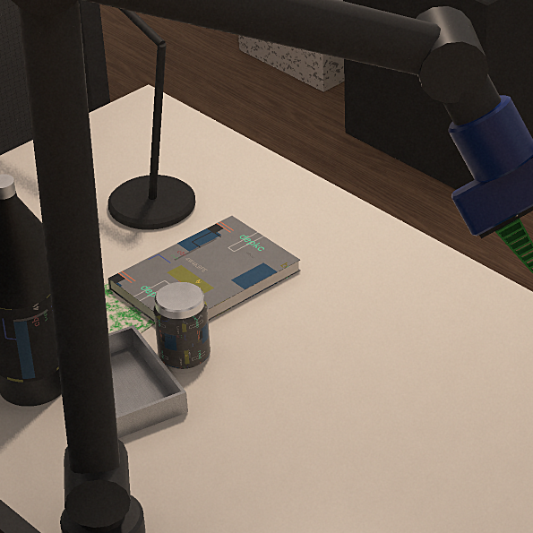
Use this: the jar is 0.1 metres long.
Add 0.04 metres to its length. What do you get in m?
0.14 metres

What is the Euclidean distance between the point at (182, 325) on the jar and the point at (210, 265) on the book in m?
0.19 metres

